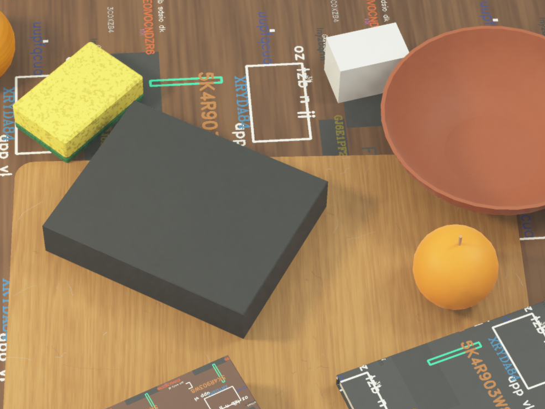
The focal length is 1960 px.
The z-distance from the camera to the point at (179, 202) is 1.5 m.
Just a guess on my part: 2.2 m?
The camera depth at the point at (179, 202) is 1.5 m.
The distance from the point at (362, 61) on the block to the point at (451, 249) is 0.2 m.
